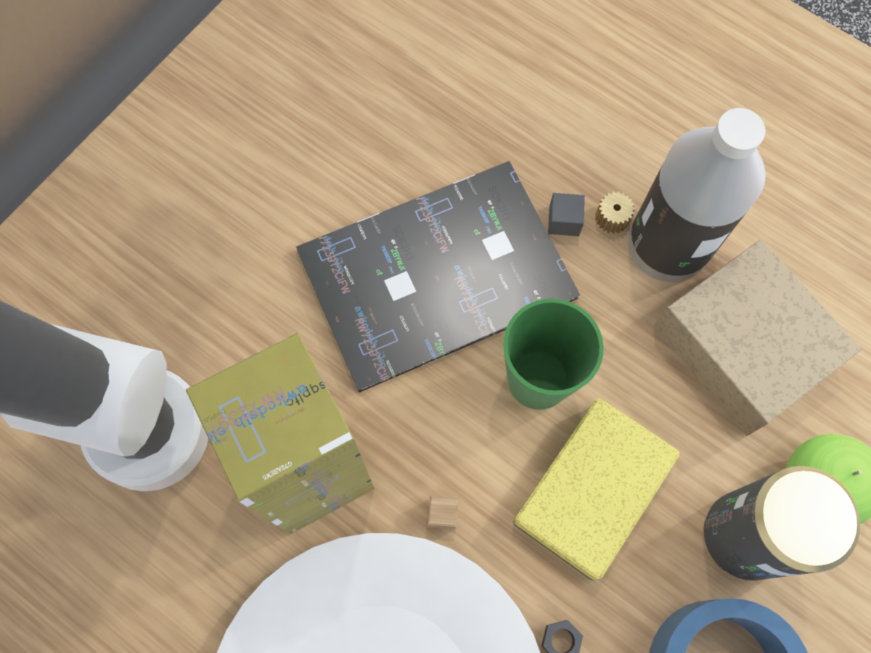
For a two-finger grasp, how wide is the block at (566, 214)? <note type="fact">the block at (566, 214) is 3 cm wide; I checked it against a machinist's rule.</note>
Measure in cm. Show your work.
Actual size ≈ 3.0 cm (from the question)
There's nothing to calculate: the width is 3.0 cm.
